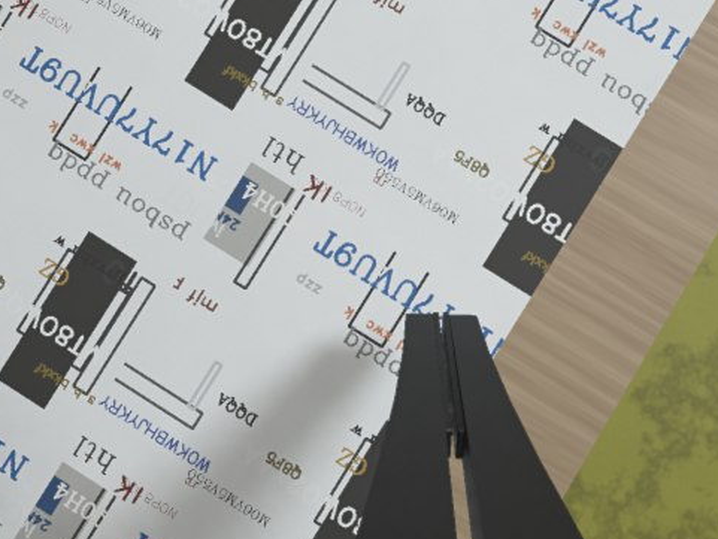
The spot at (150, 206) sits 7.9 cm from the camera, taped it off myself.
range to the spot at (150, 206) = 7.9 cm
